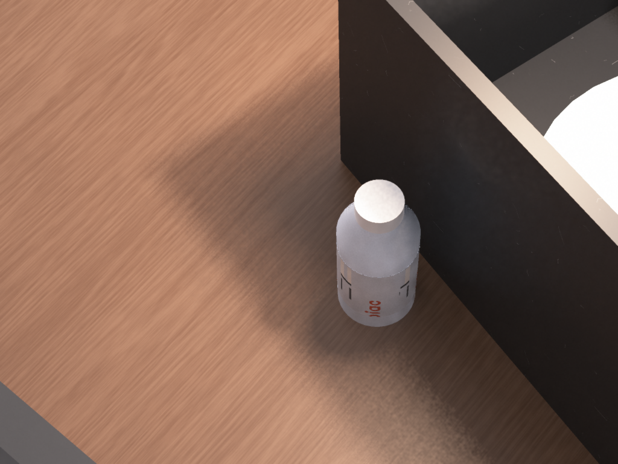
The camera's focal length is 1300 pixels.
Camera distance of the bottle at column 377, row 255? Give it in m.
0.789
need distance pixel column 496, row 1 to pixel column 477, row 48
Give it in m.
0.044
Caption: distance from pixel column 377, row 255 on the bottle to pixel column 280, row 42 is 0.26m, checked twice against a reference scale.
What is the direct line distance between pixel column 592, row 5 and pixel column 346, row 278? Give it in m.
0.303
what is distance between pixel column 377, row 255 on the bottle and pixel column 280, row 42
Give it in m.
0.26
